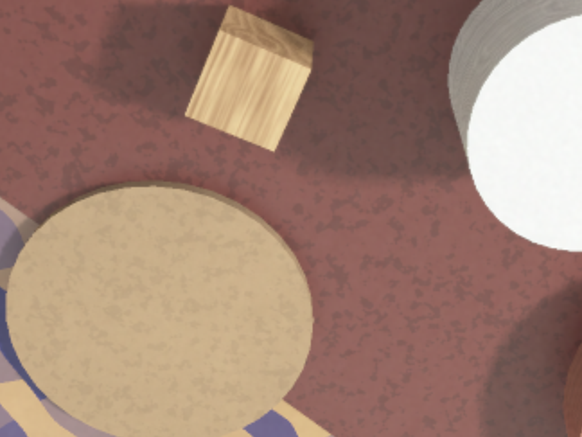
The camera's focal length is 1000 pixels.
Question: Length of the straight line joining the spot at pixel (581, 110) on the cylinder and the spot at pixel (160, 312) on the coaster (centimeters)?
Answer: 14cm or so.

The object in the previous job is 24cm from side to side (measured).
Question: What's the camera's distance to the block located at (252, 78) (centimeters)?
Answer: About 24.4cm.

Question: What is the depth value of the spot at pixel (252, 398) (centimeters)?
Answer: Somewhere near 31.1cm.

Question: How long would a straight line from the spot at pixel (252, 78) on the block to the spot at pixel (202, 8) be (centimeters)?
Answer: Close to 3cm.

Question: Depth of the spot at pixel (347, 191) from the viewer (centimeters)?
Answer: 28.2cm, roughly.

